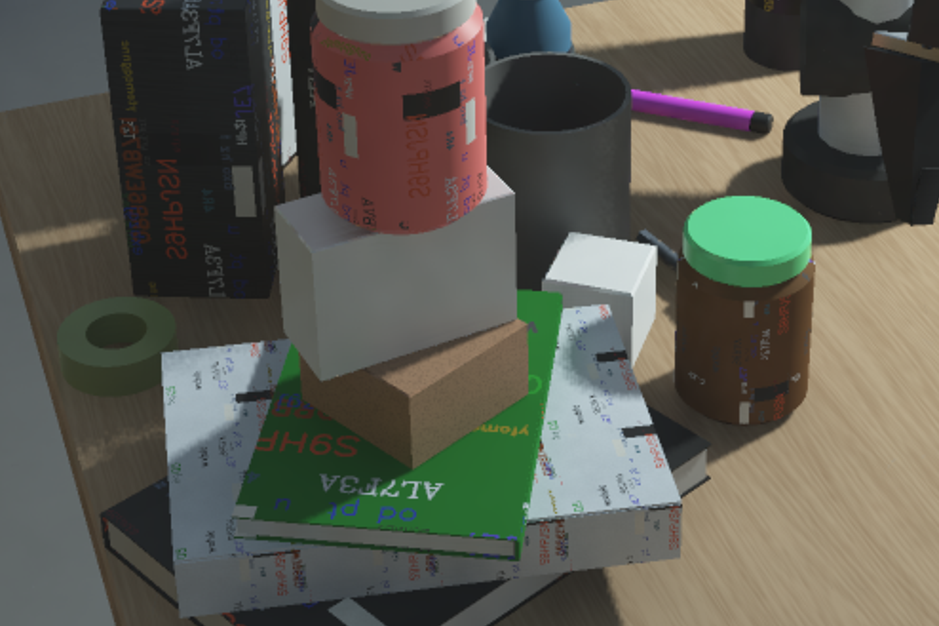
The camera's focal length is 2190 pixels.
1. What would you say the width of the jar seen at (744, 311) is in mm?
63
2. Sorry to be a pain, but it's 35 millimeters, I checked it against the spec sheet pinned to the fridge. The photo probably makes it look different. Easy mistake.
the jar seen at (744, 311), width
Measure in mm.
35
